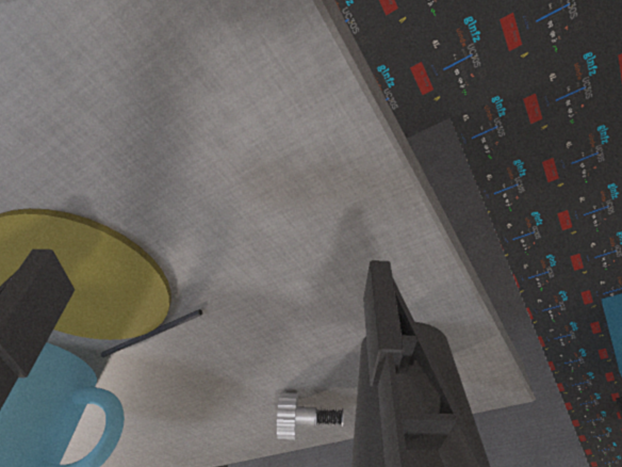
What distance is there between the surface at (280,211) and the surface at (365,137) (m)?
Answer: 0.05 m
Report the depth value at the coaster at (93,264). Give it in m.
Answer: 0.206 m
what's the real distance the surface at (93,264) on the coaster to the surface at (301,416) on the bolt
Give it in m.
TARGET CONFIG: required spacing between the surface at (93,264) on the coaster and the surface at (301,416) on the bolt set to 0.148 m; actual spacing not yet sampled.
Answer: 0.159 m
